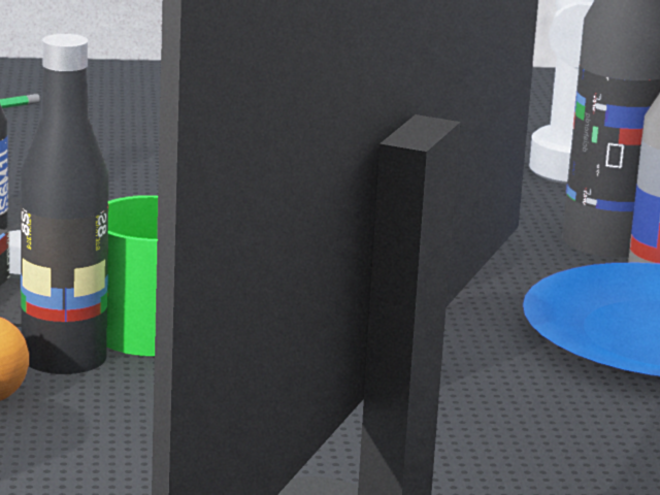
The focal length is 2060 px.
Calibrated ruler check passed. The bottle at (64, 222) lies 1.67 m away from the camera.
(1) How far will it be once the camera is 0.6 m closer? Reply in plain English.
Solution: Going by the figure you gave, it's 1.07 m.
